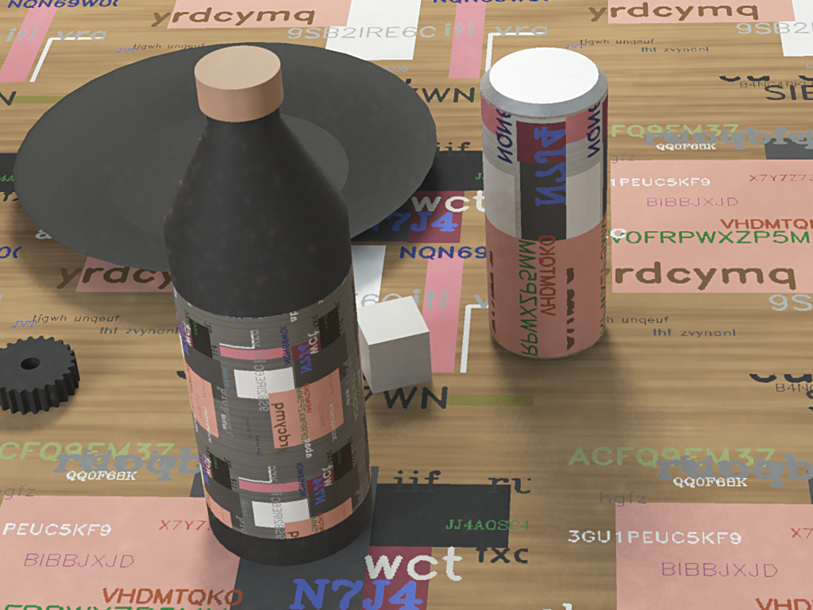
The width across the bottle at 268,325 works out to 2.6 in.
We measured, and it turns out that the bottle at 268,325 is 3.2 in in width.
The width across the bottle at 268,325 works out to 3.2 in.
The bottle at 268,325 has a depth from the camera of 33.9 in.
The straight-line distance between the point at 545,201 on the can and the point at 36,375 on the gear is 11.5 in.
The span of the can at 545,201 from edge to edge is 2.5 in.
